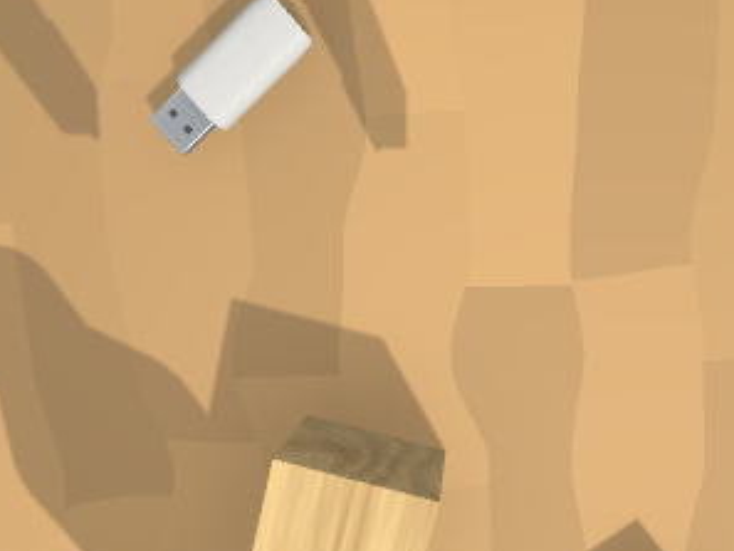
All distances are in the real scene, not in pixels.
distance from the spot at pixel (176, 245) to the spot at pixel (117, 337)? about 0.032 m
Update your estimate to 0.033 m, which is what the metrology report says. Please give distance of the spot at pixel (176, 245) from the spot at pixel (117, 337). 0.033 m
